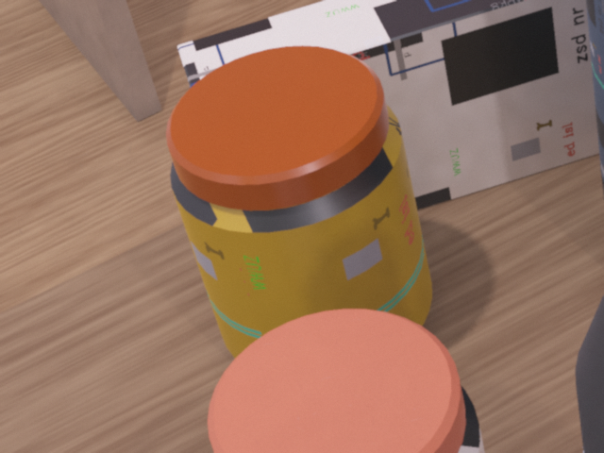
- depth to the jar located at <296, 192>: 0.473m
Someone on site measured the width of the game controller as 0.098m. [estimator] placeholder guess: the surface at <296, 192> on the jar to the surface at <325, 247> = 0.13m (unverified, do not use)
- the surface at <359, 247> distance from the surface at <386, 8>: 0.113m
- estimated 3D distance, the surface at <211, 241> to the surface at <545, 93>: 0.159m
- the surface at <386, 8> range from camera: 0.557m
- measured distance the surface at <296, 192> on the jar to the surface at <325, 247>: 0.024m
